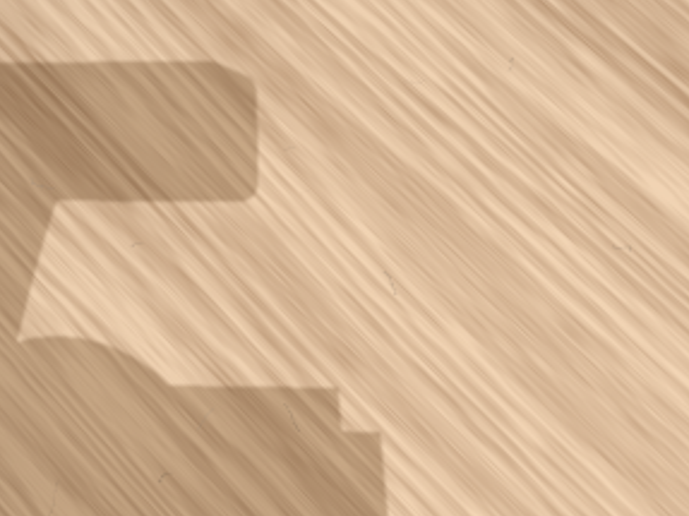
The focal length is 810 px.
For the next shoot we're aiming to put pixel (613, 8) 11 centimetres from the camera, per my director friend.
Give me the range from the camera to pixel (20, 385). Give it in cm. 17.8 centimetres.
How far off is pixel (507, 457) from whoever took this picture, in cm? It's roughly 16.8 centimetres from the lens.
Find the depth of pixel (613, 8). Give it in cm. 17 centimetres or so.
